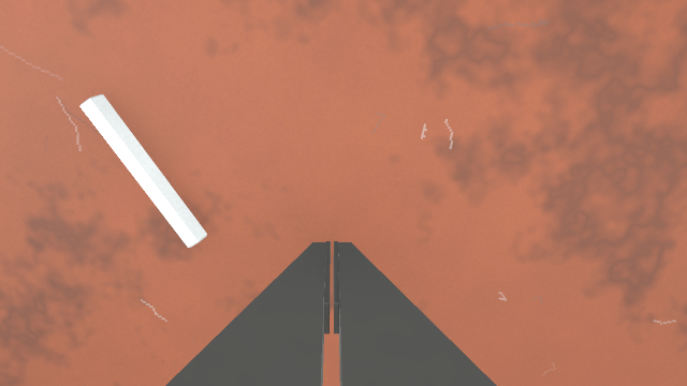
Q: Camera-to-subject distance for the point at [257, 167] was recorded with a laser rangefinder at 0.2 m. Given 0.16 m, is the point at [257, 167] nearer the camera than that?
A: no
